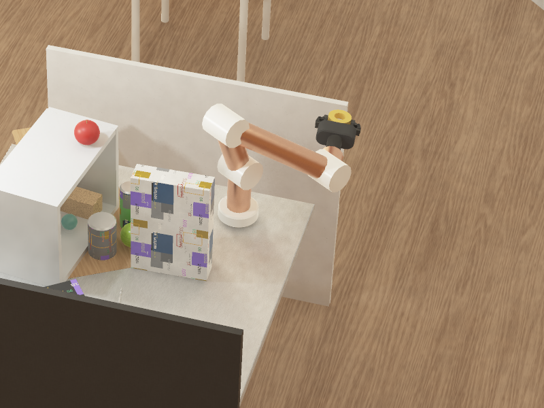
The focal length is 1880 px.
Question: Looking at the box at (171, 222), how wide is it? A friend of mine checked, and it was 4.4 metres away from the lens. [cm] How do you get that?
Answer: Depth ≈ 440.0 cm (as stated)
Endpoints: (130, 220), (212, 223)
Size in the image = √((212 − 130)² + (223 − 220)²) = 82 px
Actual size = depth × size in the image / focal length = 440.0 × 82 / 1880 = 19.2 cm
